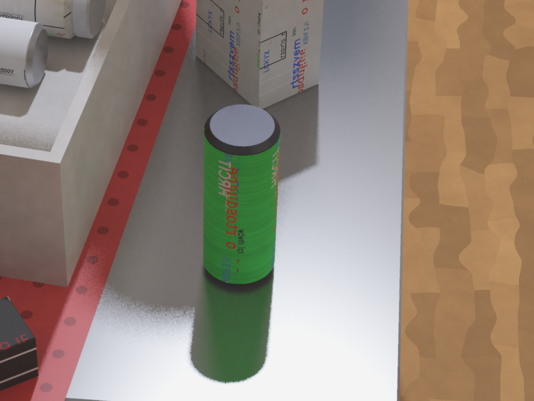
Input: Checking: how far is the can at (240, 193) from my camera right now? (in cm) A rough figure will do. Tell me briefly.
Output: The can at (240, 193) sits 131 centimeters from the camera.
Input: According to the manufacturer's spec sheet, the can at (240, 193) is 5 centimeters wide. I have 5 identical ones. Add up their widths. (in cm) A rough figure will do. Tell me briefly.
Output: That comes to 25 centimeters.
